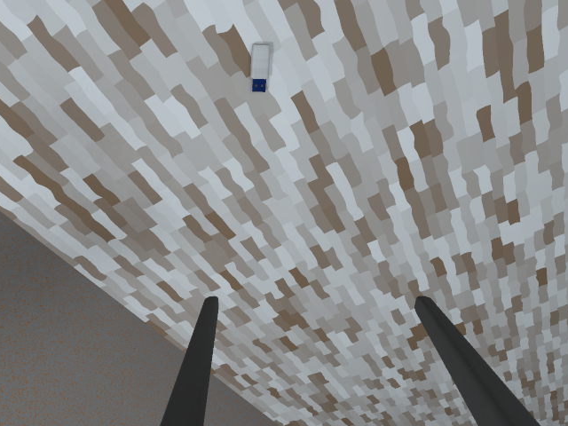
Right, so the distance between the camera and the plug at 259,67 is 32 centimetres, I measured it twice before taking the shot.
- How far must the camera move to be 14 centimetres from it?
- 18 centimetres
